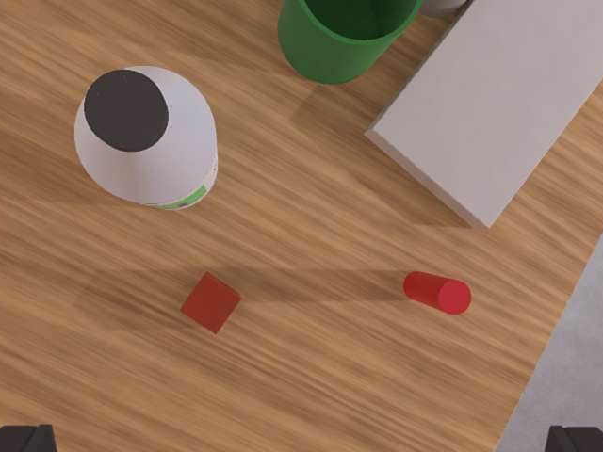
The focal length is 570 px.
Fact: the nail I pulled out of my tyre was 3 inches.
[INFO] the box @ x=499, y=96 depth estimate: 17 inches
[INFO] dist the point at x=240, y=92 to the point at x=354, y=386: 9.5 inches
